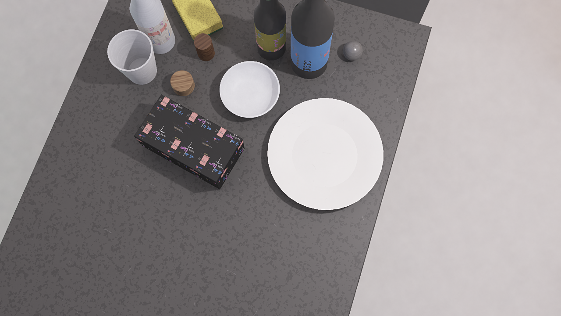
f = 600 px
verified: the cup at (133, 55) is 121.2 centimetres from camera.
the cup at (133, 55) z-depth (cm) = 121.2
